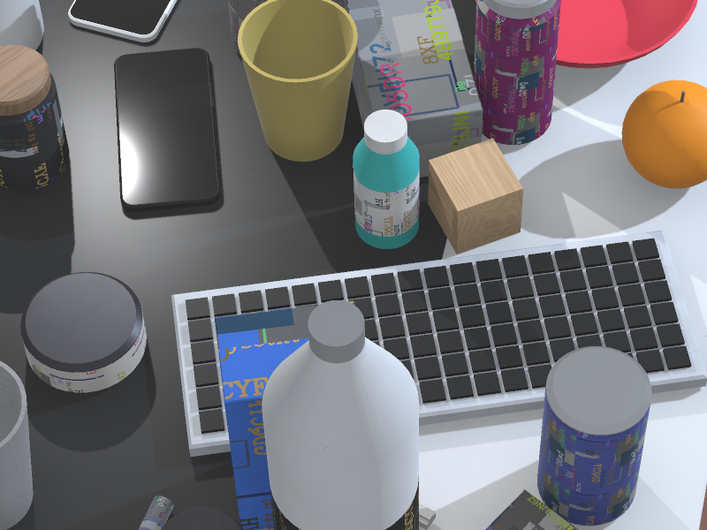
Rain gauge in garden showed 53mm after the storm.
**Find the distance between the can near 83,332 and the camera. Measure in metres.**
1.44

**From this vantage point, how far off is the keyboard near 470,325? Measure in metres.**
1.46

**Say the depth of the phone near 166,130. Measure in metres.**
1.59

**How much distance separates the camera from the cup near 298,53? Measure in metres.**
1.57

